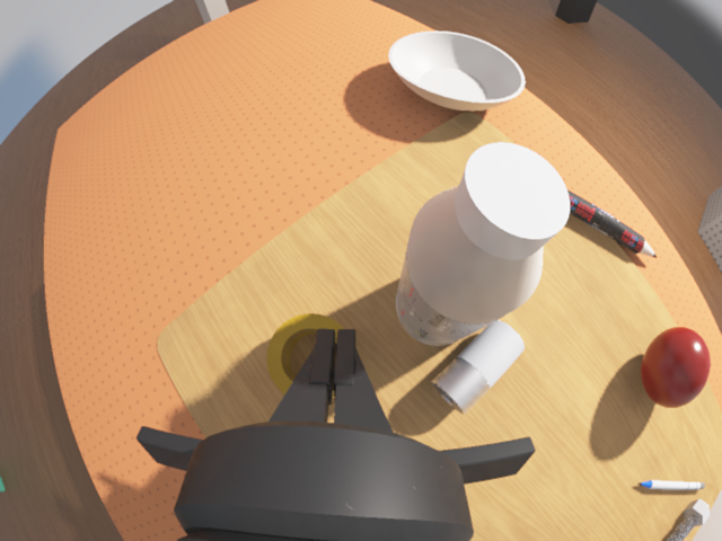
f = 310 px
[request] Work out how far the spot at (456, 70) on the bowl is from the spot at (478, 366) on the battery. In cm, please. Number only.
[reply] 27.9
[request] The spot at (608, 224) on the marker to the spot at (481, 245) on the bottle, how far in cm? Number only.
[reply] 19.1
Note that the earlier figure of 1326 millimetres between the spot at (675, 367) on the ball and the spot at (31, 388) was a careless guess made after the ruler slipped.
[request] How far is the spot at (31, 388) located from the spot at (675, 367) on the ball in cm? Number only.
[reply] 193.6
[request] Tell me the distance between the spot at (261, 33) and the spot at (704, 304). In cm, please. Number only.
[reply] 61.3
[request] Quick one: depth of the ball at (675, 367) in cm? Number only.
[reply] 11.3
